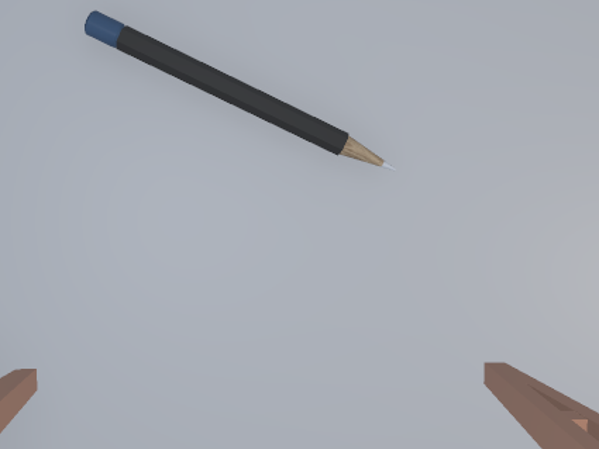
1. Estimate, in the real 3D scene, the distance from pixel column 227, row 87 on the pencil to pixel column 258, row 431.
15.5 centimeters
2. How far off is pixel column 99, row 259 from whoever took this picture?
25.6 centimeters
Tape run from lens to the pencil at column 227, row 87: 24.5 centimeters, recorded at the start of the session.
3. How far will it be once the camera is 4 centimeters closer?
20.5 centimeters
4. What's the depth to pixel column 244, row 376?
27 centimeters
